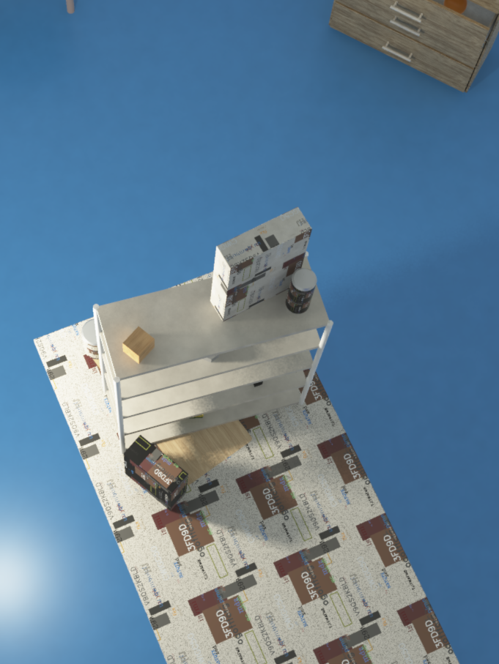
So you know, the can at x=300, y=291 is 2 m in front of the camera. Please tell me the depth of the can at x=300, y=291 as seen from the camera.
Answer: 2 m
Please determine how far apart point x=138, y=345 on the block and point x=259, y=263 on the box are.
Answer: about 0.26 m
